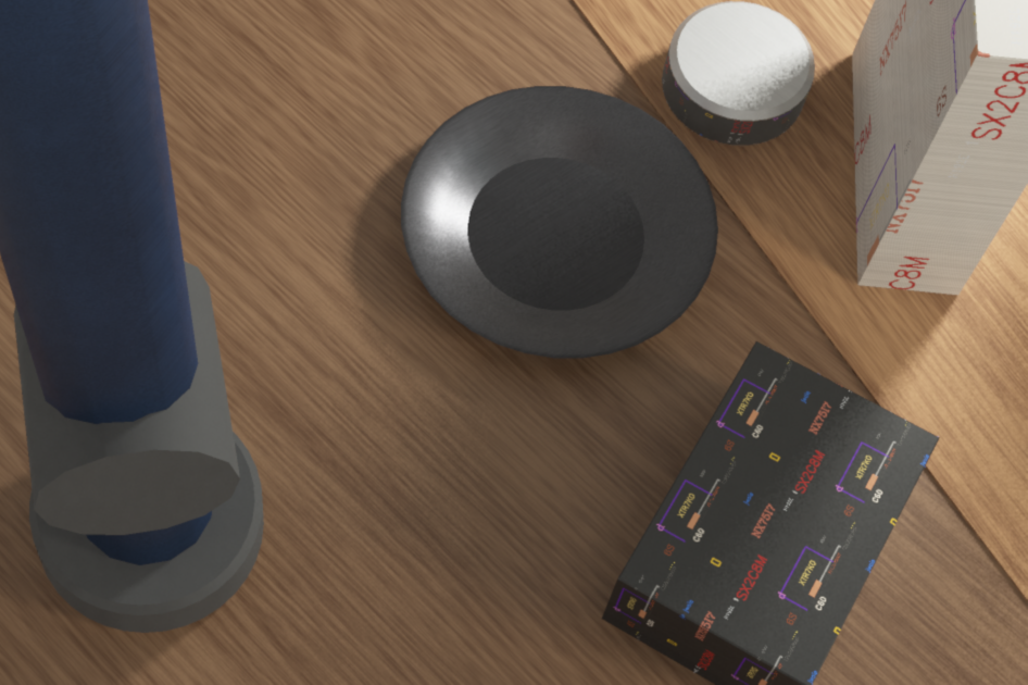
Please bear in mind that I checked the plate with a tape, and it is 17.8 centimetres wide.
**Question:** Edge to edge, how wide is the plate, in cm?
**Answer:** You said it's 17.8 cm.

